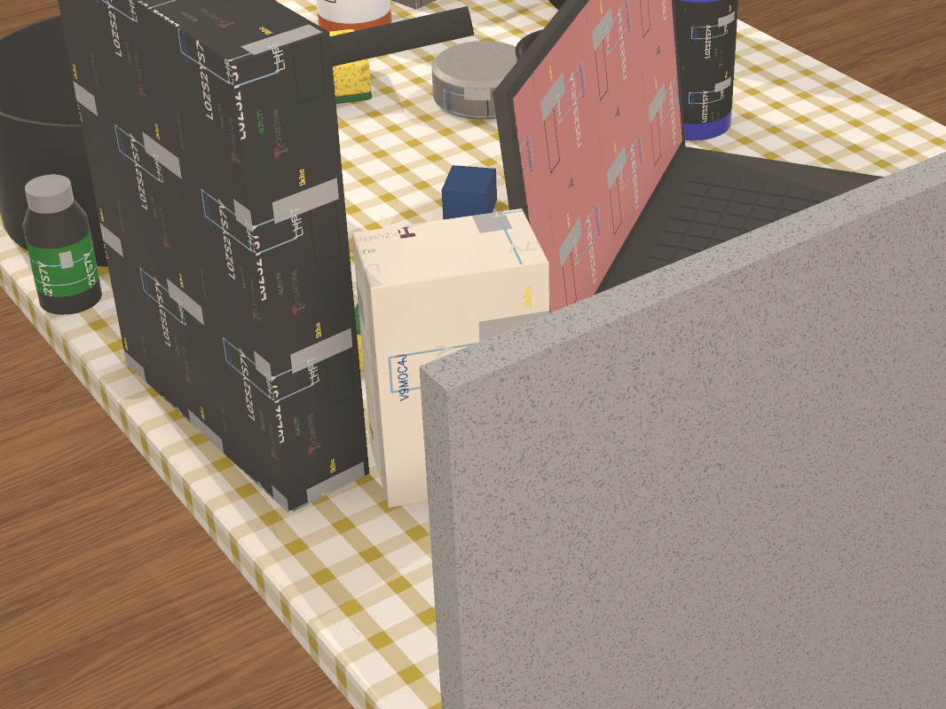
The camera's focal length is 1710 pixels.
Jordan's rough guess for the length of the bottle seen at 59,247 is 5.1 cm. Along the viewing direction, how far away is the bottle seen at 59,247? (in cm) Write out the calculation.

True size ≈ 9.7 cm
Edges: (45, 176), (74, 313)
Apparent size = √((74 - 45)² + (313 - 176)²) = 140 px
Depth = focal length × true size / apparent size = 1710 × 9.7 / 140 = 118.5 cm
